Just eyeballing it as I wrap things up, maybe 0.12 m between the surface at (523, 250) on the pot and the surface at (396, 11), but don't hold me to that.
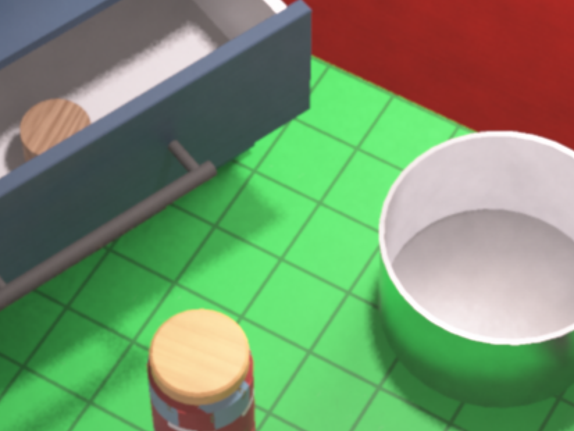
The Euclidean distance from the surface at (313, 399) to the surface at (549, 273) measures 0.2 m.
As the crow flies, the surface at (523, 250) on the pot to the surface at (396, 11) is 0.42 m.
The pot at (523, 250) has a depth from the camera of 1.63 m.
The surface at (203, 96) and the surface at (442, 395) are 0.29 m apart.
